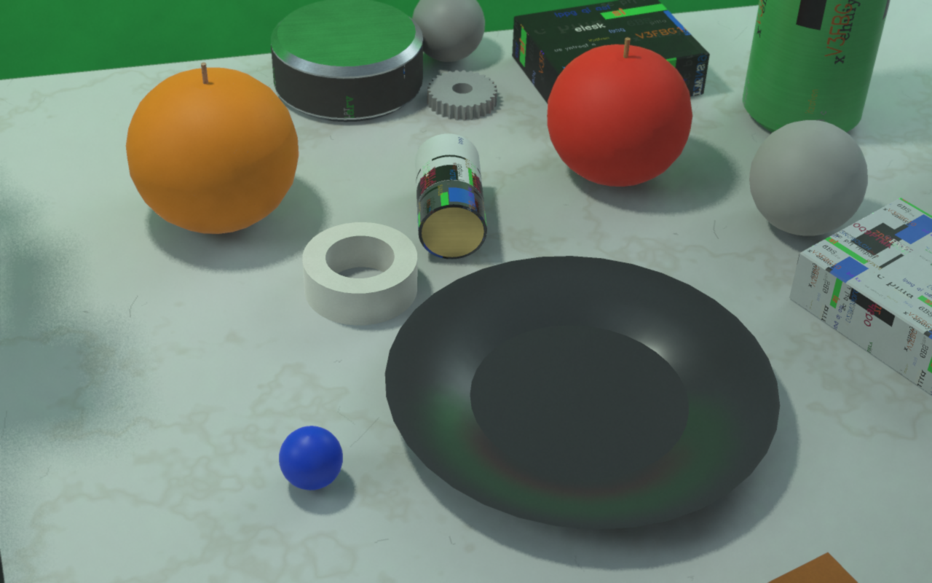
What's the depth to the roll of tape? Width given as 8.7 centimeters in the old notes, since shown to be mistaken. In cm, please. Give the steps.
True span ≈ 5.2 cm
Edges: (303, 274), (416, 274)
Span in pixels = 416 - 303 = 113 px
Focal length ≈ 1360 px
Depth = focal length · true span / span in pixels = 1360 · 5.2 / 113 = 62.6 cm
